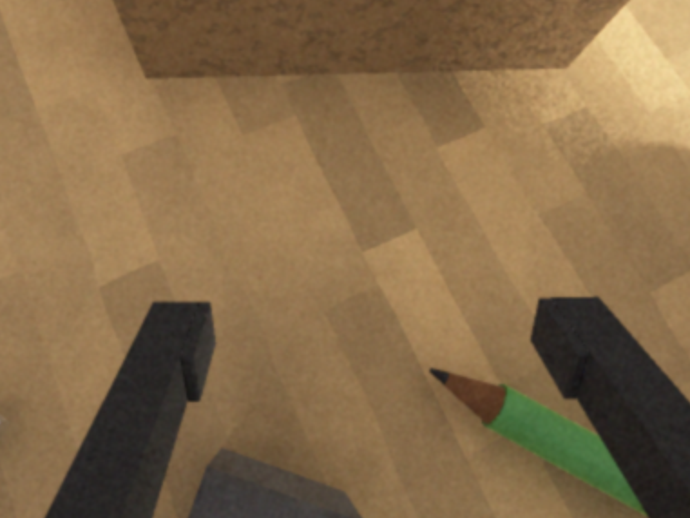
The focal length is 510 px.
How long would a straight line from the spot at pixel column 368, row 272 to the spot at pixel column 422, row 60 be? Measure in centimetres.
6.5 cm or so.
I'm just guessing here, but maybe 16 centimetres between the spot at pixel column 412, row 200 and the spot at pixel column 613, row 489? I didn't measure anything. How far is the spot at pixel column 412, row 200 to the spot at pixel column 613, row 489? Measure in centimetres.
Roughly 8.4 cm in a straight line.
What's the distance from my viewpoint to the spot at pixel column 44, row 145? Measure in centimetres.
Depth: 13.6 cm.
